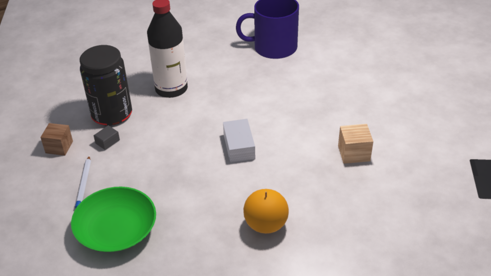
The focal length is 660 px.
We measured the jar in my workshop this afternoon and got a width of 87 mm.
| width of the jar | 87 mm |
